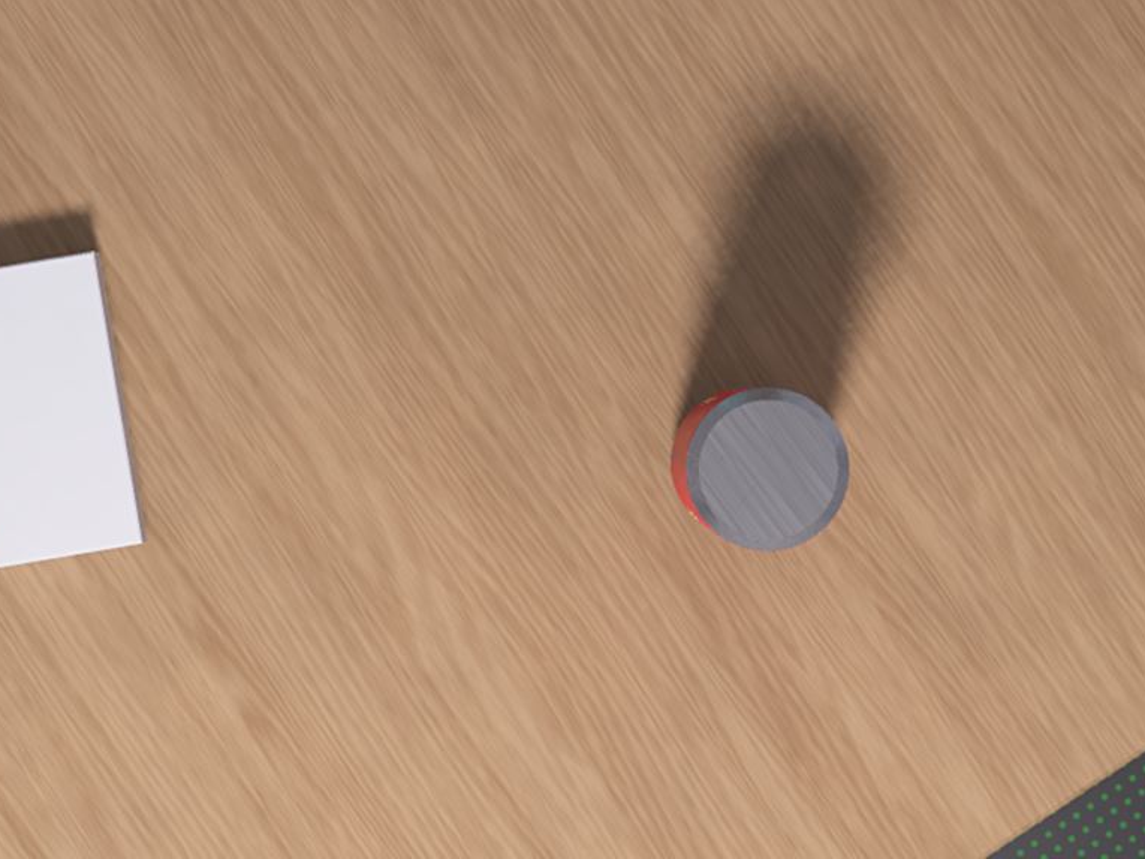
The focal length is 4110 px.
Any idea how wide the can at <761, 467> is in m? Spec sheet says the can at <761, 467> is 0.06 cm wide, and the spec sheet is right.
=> That 0.06 cm doesn't fit this picture. I'd estimate 0.06 m.
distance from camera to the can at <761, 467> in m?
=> Around 1.32 m.
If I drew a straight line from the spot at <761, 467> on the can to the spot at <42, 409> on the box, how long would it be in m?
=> About 0.27 m.
